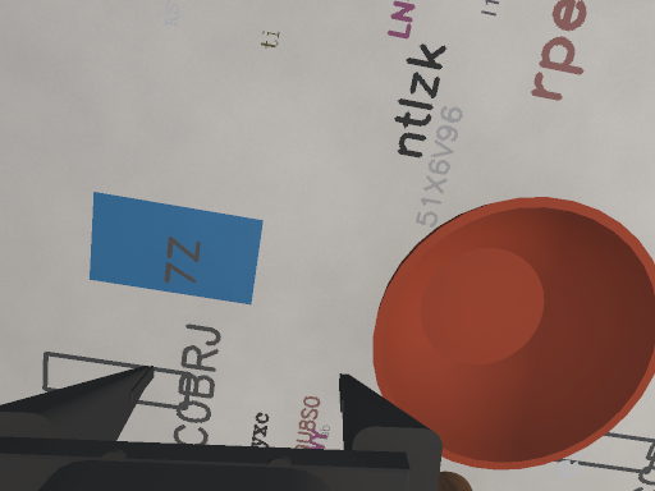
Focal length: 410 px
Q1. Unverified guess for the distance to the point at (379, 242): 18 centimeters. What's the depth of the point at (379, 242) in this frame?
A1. Close to 16 centimeters.

